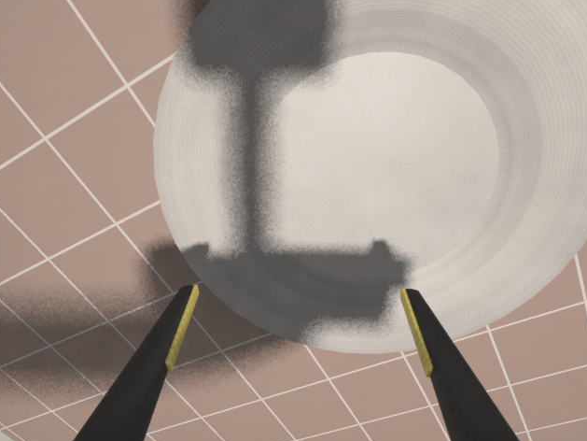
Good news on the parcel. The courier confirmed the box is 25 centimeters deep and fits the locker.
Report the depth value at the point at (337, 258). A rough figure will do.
18 centimeters.

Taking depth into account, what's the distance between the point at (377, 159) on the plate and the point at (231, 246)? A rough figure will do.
8 centimeters.

